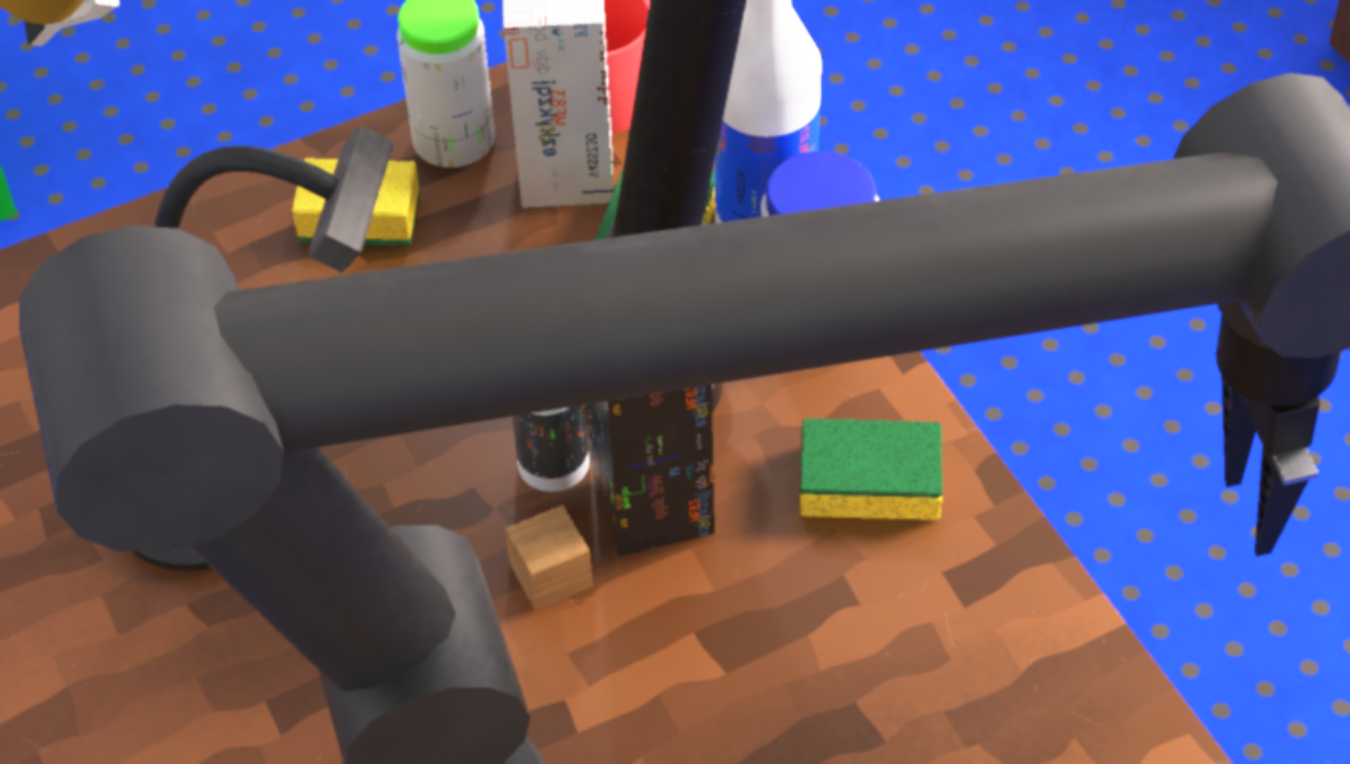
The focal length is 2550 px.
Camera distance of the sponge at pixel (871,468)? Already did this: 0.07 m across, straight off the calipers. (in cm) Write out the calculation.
Physical size ≈ 7.0 cm (from the question)
Endpoints: (870, 516), (872, 420)
Size in pixels = √((872 − 870)² + (516 − 420)²) = 96 px
Depth = focal length × physical size ÷ size in pixels = 2550 × 7.0 ÷ 96 = 185.9 cm
